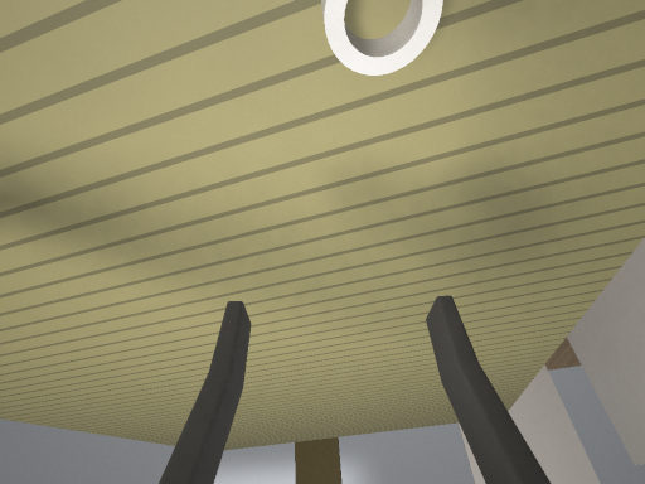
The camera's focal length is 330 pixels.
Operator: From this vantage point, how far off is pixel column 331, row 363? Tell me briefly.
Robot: Close to 543 millimetres.
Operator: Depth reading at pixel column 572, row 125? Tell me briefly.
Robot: It's about 207 millimetres away.
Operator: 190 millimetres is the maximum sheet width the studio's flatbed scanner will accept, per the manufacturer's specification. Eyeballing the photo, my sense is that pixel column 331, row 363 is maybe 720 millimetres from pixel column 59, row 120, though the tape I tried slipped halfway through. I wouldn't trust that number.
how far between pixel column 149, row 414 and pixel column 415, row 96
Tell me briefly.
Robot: approx 839 millimetres
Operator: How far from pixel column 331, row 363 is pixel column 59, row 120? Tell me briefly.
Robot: approx 475 millimetres
